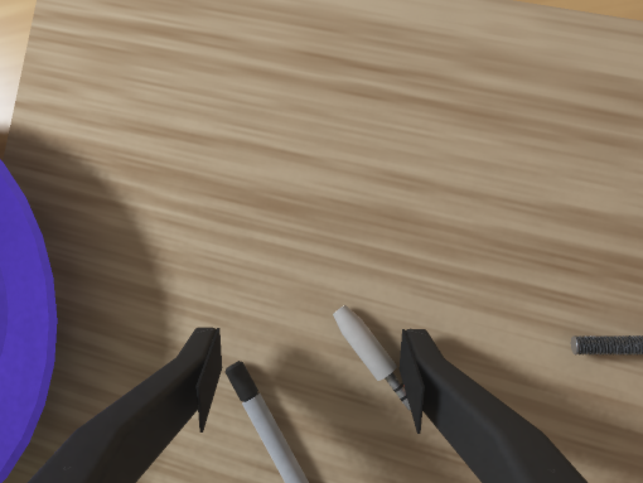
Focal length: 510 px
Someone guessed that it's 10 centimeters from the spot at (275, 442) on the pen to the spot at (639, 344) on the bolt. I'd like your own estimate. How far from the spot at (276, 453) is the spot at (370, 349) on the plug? 4.8 centimeters
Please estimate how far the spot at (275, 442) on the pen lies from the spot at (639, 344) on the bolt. 11.9 centimeters
